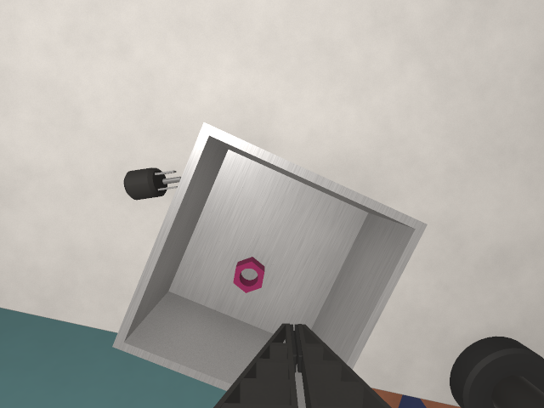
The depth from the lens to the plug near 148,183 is 189 mm.
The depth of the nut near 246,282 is 222 mm.
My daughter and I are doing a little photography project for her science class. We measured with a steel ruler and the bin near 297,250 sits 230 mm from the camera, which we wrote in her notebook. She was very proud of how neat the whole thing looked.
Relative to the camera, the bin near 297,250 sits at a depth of 230 mm.
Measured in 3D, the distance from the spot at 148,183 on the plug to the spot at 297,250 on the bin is 141 mm.
